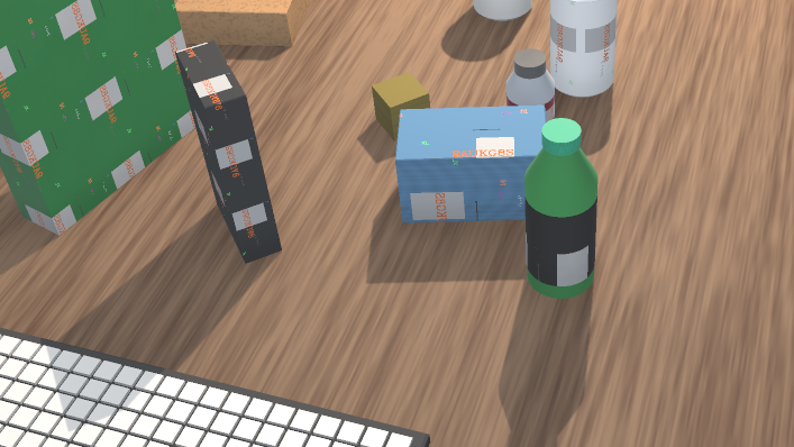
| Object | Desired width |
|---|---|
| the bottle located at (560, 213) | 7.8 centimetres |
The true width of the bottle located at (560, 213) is 5.6 centimetres.
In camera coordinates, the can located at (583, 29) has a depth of 106.9 centimetres.
